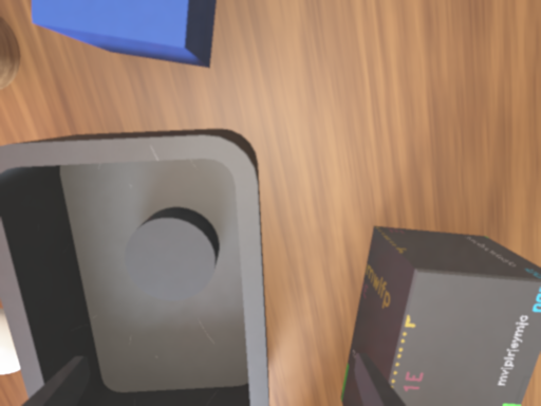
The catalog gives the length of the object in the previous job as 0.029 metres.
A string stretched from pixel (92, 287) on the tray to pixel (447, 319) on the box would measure 0.154 metres.
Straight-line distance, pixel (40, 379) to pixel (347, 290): 0.134 metres.
